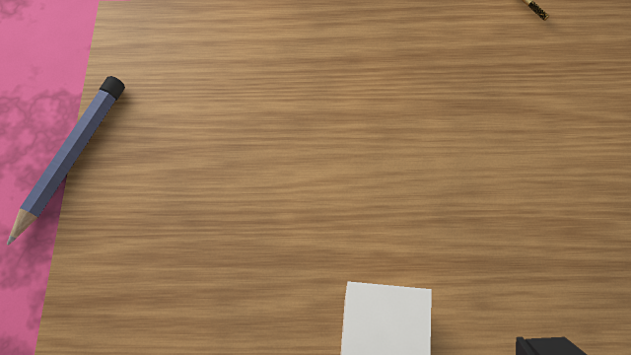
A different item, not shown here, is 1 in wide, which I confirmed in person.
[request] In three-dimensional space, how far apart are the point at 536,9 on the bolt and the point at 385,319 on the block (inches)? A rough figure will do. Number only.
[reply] 8
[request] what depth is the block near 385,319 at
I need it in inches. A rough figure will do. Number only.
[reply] 9
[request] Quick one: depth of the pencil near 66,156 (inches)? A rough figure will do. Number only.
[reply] 11
